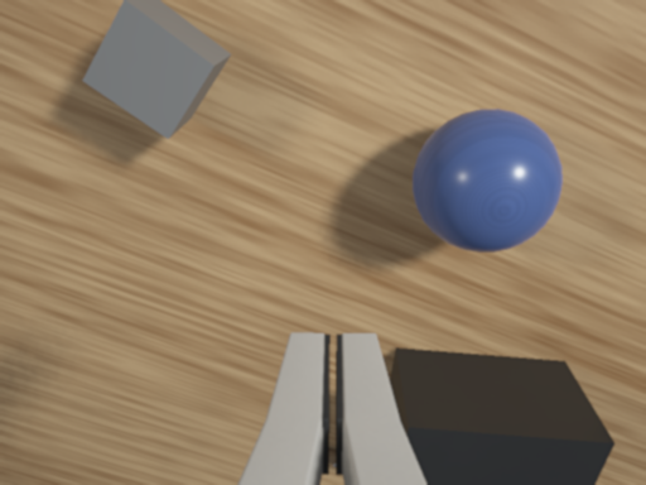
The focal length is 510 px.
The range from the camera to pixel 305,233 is 9.7 inches.
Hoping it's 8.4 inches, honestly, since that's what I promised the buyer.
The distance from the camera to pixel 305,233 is 9.7 inches.
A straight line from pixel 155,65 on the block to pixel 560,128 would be 6.6 inches long.
